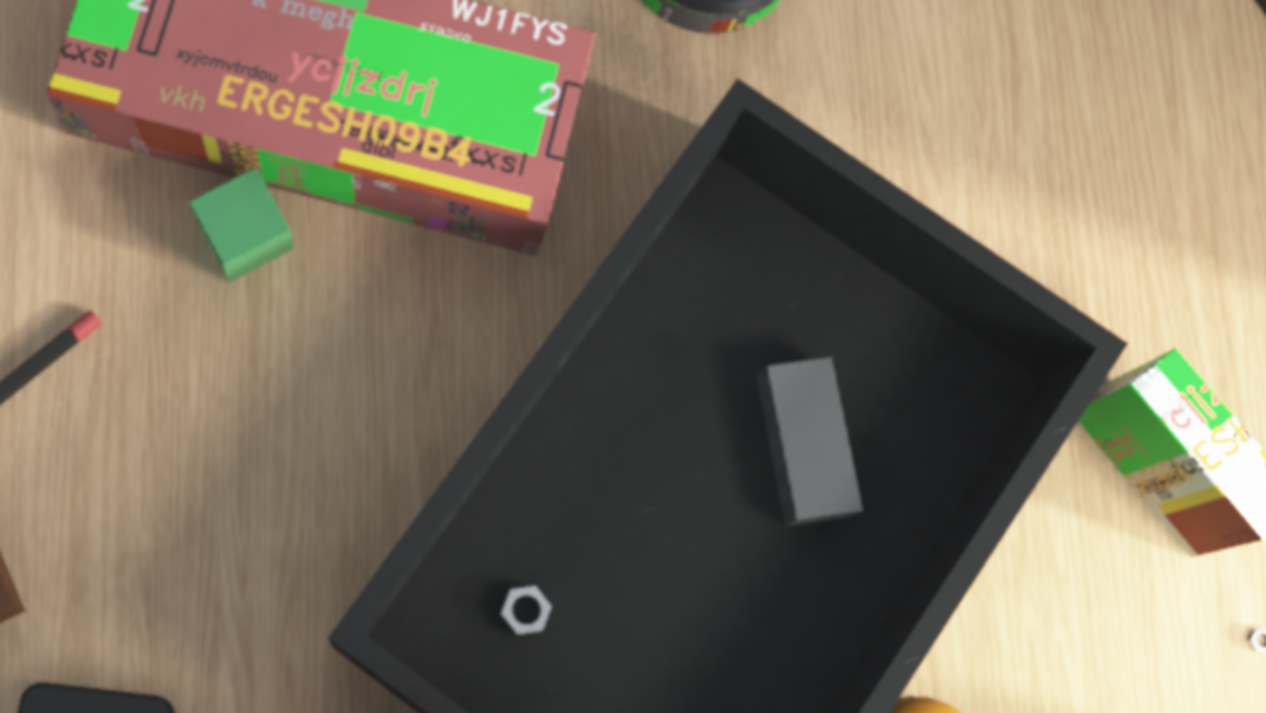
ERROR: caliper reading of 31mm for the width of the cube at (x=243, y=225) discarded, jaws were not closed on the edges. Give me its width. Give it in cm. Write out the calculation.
Distance ≈ 88.8 cm
Endpoints: (208, 242), (276, 206)
Size in the image = √((276 − 208)² + (242 − 206)²) = 77 px
Focal length ≈ 1970 px
Physical size = distance × size in the image ÷ focal length = 88.8 × 77 ÷ 1970 = 3.5 cm
